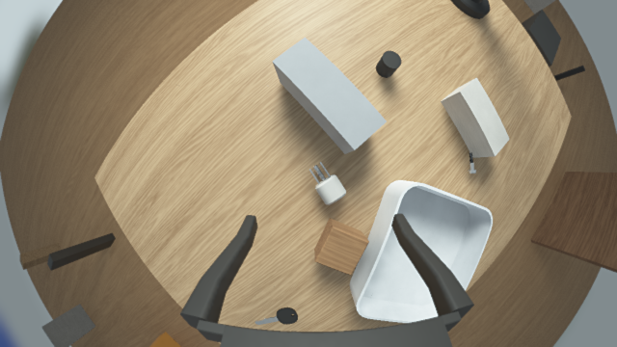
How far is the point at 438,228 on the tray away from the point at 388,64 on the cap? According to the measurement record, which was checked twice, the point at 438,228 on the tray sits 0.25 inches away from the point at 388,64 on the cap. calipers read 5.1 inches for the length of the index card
Roughly 8 inches. The 0.25 inches figure must have the wrong number or unit.
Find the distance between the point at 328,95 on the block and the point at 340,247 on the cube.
~5.5 inches
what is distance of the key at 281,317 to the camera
~9.7 inches
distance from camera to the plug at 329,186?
~8.5 inches
